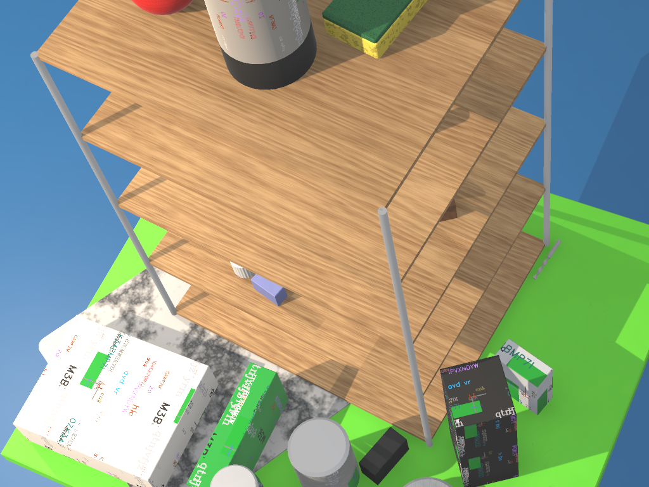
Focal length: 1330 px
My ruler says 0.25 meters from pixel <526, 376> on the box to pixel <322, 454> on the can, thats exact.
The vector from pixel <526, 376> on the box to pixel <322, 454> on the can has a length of 0.25 meters.
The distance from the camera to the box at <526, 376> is 1.52 meters.
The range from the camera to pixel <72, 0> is 3.04 meters.
